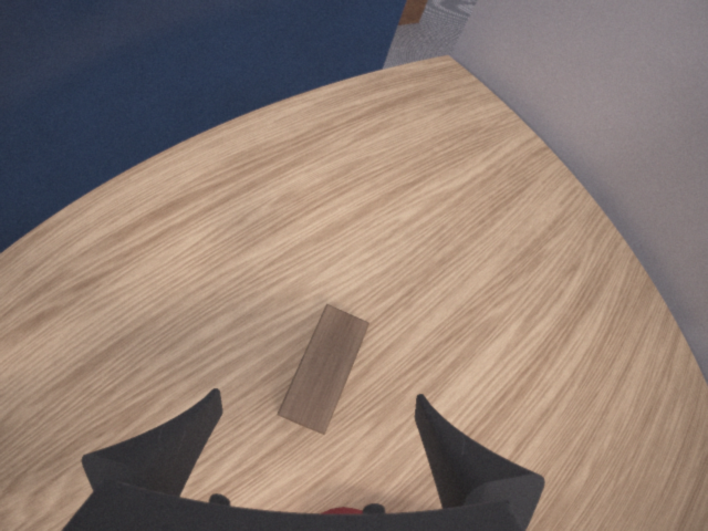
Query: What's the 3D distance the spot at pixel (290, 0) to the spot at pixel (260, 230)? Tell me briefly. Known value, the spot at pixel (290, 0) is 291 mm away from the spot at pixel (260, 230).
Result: 291 mm
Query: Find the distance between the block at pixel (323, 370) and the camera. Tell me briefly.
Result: That's 200 mm.
